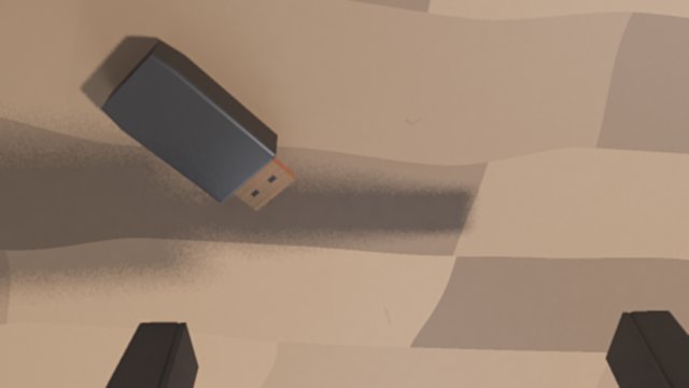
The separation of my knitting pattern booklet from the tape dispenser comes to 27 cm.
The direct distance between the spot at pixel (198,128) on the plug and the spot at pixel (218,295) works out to 6 cm.
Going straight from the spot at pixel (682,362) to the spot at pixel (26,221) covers 16 cm.
